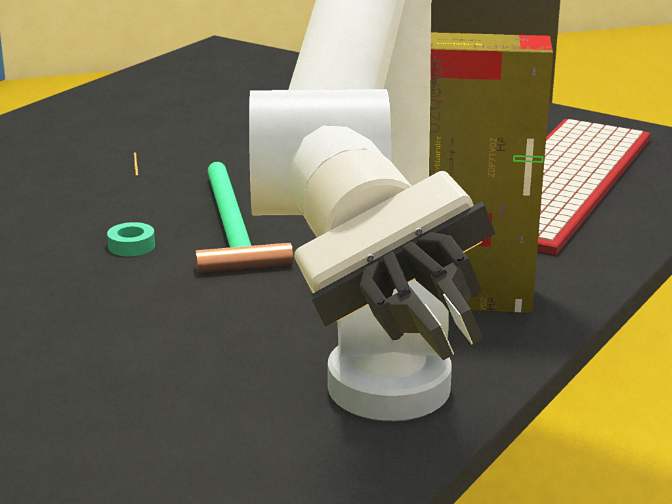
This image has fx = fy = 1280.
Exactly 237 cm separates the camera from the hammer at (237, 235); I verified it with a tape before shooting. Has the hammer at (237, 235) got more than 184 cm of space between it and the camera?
yes

